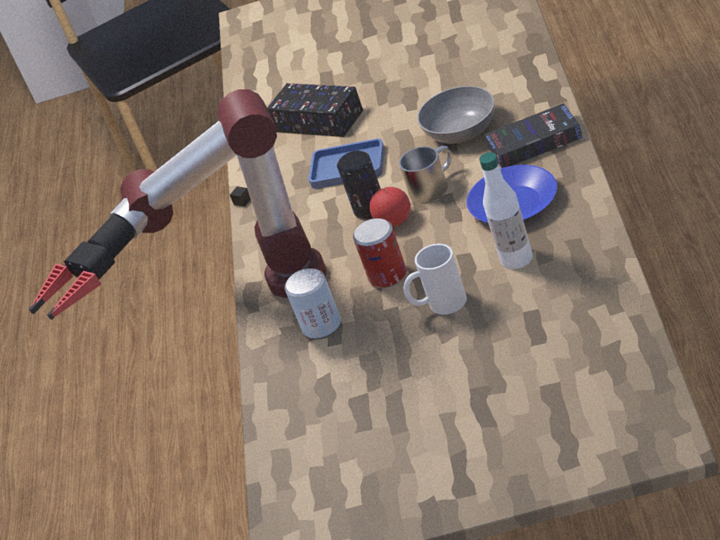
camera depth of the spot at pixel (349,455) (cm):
259
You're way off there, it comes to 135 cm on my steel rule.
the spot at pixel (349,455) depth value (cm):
135
